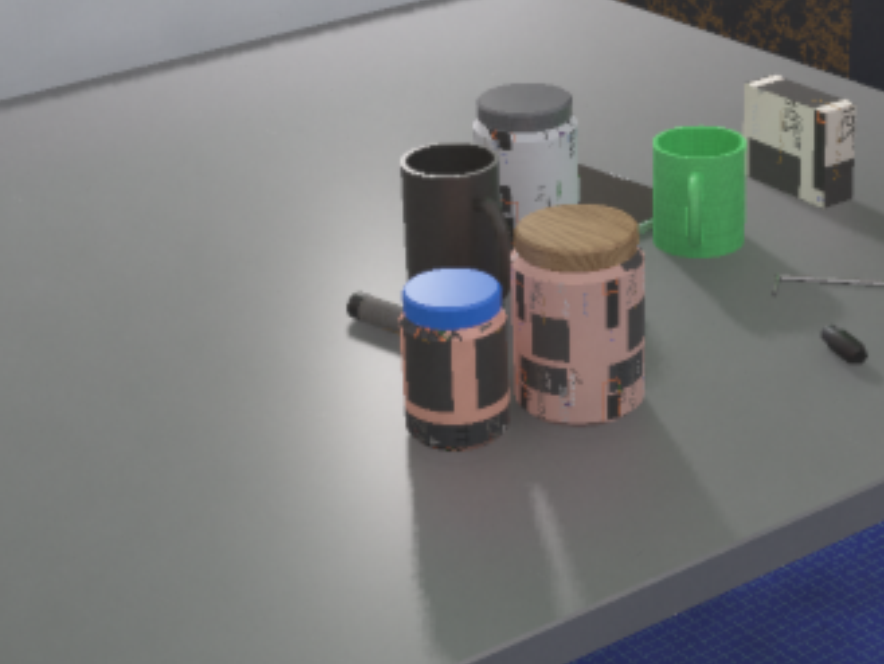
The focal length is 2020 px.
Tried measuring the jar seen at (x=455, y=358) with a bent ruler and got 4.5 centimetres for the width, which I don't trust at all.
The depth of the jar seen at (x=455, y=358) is 117.2 centimetres.
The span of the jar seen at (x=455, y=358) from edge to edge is 6.1 centimetres.
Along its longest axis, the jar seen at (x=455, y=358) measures 10.6 centimetres.
